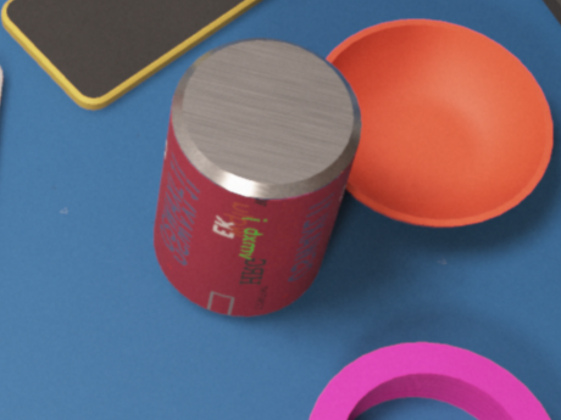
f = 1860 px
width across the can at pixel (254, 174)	0.072 m
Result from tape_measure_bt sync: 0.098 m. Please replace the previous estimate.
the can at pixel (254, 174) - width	0.098 m
